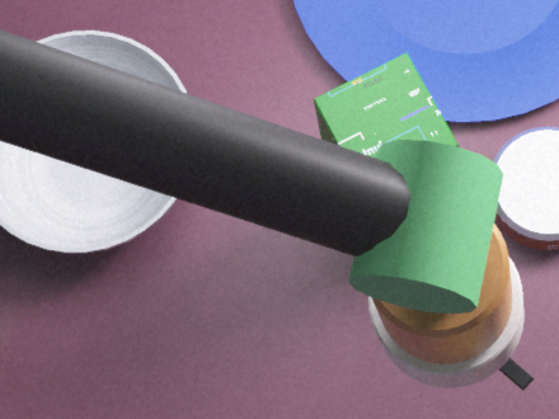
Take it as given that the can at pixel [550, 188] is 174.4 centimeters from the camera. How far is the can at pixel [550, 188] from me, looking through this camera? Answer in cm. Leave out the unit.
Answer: 174.4
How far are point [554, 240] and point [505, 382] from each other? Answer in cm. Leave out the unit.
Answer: 14.1
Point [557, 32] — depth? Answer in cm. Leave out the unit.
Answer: 182.3
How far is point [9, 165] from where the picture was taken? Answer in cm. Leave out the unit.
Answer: 181.8
